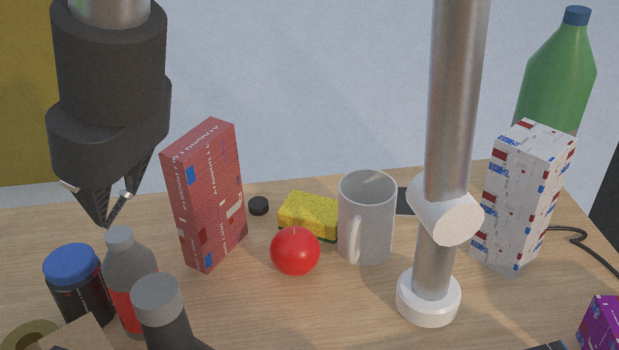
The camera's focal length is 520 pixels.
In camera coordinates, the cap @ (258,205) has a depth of 32.4 inches.
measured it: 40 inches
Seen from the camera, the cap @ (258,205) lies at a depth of 40 inches.
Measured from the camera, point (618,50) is 128.9 inches away.
